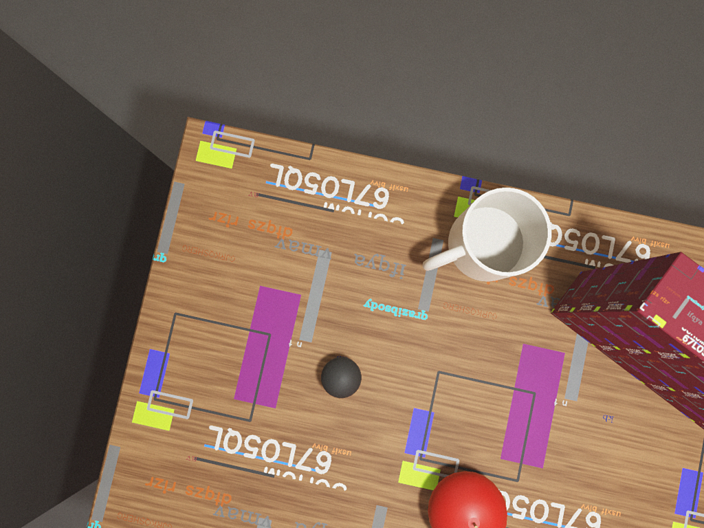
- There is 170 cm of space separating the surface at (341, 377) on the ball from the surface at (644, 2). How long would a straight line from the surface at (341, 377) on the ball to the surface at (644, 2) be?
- 170 cm
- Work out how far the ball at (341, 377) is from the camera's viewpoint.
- About 83 cm
